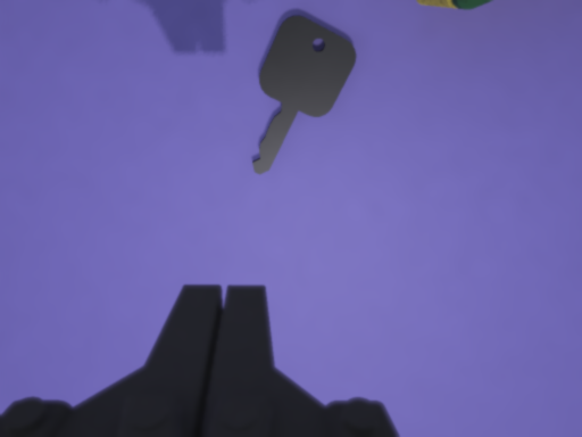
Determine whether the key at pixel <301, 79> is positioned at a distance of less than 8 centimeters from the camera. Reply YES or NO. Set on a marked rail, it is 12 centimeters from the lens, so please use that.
NO
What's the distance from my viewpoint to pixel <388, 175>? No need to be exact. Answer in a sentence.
In camera coordinates, pixel <388, 175> has a depth of 14 centimeters.
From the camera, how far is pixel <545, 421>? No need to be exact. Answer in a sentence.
Along the camera's viewing axis, pixel <545, 421> is 20 centimeters out.
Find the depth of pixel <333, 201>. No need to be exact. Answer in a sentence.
Along the camera's viewing axis, pixel <333, 201> is 14 centimeters out.
